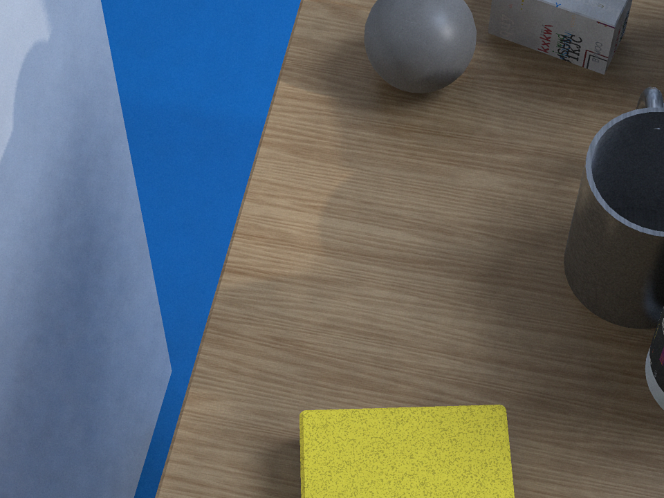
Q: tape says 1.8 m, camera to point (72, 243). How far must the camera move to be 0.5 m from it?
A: 1.3 m
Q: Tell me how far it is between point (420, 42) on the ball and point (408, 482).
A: 0.359 m
